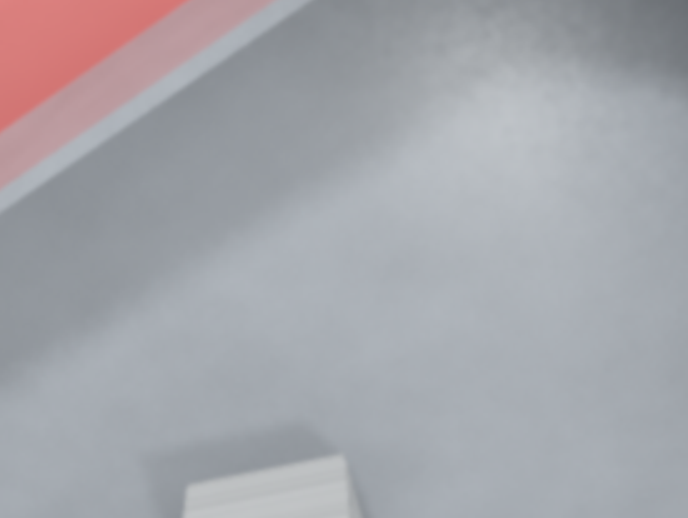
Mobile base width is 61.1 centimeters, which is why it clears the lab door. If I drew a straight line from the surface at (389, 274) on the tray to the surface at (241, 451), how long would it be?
~5.9 centimeters.
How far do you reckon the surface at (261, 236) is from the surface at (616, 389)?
~9.2 centimeters.
